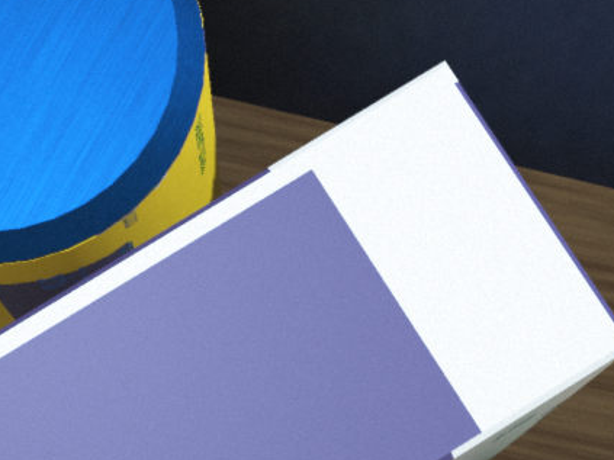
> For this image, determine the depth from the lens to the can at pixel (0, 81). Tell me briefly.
28 cm, roughly.
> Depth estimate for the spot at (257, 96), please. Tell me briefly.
Close to 40 cm.
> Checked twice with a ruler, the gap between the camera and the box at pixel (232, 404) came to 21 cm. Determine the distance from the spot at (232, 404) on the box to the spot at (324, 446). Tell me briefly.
I get 1 cm.
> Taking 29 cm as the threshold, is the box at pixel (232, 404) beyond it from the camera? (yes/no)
no
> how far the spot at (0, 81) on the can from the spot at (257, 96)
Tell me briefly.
I get 13 cm.
